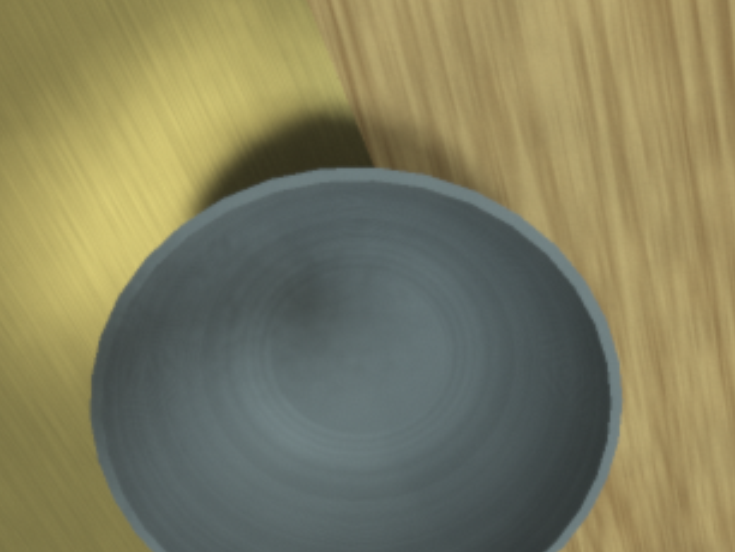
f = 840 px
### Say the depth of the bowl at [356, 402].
268mm

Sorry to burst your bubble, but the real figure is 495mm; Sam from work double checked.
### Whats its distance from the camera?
495mm

